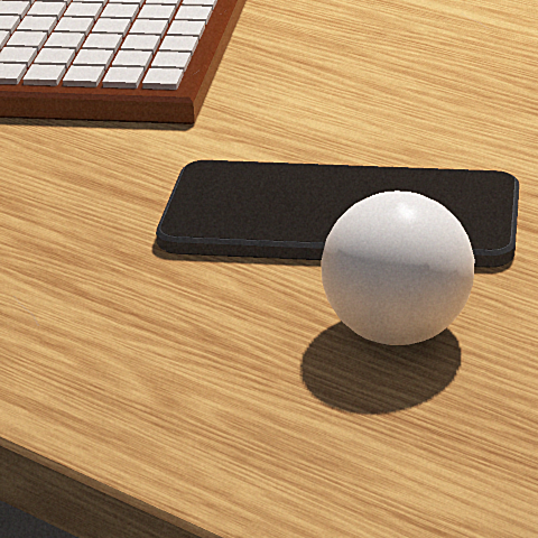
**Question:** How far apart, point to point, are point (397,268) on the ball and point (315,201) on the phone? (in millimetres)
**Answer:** 123 mm

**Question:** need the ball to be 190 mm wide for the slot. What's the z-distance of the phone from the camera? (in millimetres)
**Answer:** 741 mm

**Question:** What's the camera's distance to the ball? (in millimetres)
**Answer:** 625 mm

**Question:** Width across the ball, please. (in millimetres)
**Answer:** 55 mm

